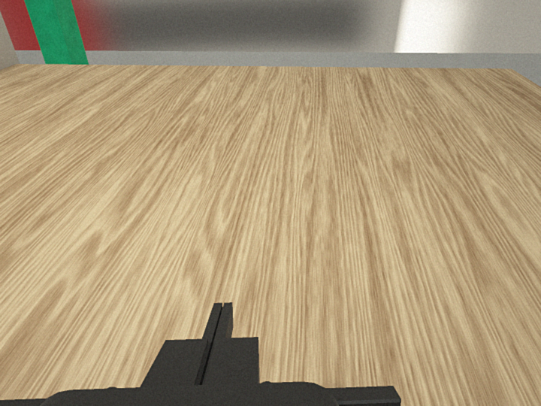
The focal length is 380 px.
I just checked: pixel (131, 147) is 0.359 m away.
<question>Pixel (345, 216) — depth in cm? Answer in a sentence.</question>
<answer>It's 26.1 centimetres away.</answer>
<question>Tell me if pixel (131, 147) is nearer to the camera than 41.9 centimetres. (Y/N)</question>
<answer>Y.</answer>
